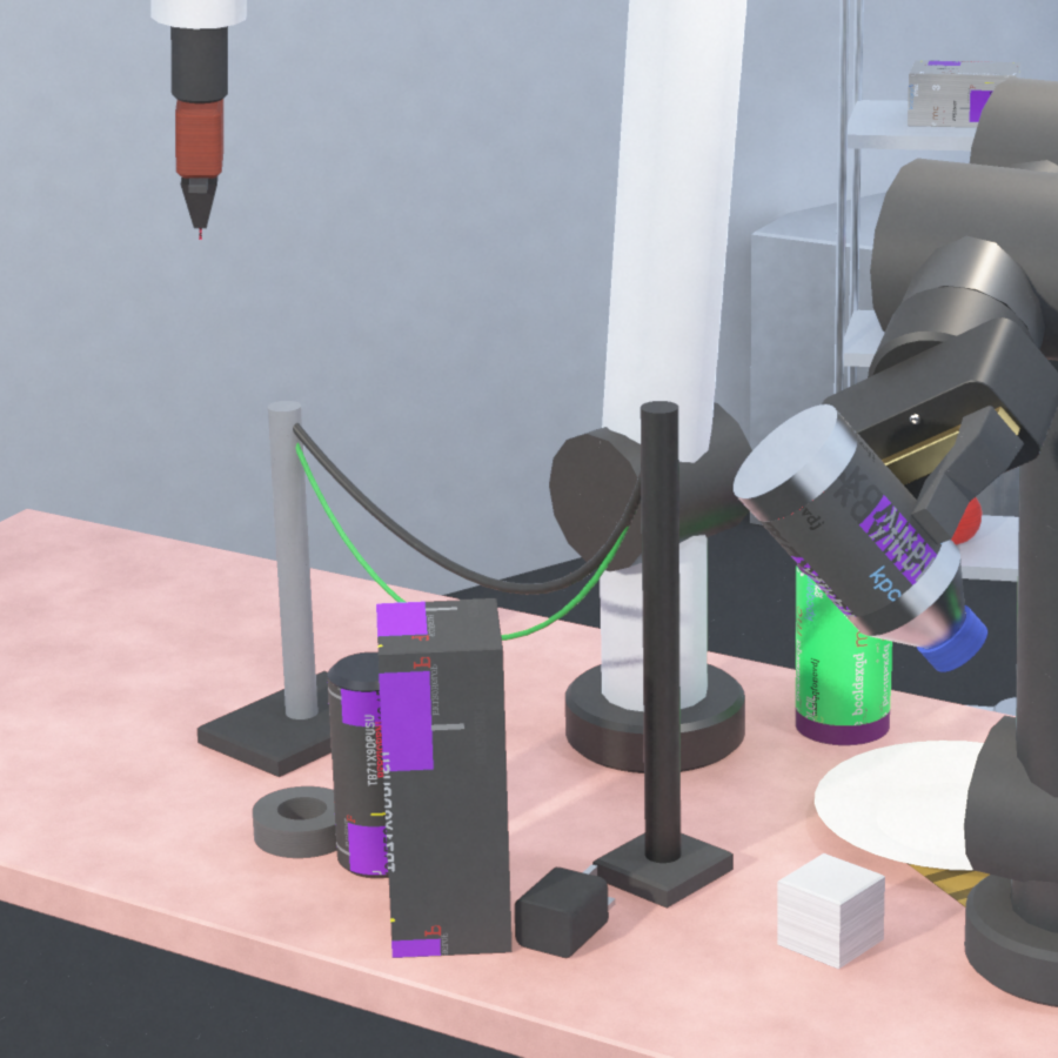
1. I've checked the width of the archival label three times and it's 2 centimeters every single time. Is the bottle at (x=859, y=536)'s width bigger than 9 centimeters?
no
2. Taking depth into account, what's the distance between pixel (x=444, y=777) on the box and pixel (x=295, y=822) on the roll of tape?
approximately 20 centimeters
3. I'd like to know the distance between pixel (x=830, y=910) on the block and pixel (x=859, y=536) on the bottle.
approximately 44 centimeters
